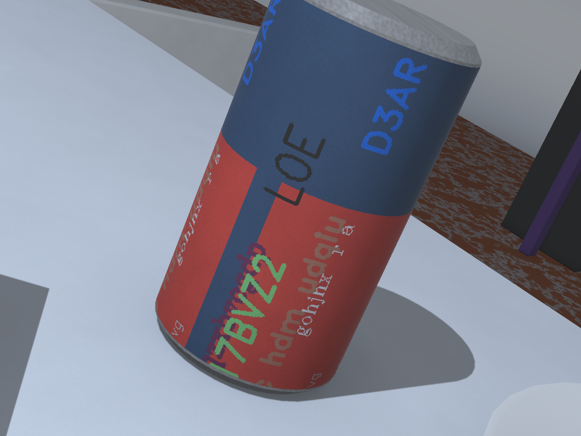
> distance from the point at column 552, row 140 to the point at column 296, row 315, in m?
~3.158 meters.
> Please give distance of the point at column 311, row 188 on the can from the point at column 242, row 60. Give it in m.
~1.279 meters.
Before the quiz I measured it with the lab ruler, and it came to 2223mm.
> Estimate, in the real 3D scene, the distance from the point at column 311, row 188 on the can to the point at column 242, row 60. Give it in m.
2.223 meters.
